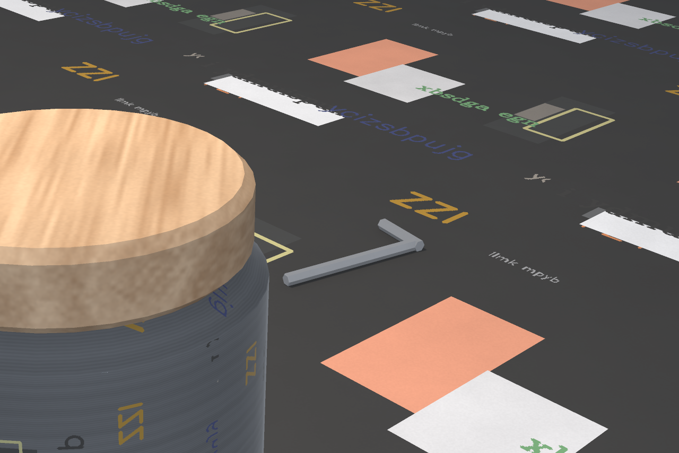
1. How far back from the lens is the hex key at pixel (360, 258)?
433 mm from the camera.
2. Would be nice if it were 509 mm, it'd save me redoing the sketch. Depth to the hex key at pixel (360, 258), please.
It's roughly 433 mm from the lens.
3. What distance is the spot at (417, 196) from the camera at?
I'd say 495 mm.
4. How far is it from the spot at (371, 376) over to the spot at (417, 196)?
The distance is about 141 mm.
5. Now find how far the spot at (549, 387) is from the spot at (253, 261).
They're about 169 mm apart.
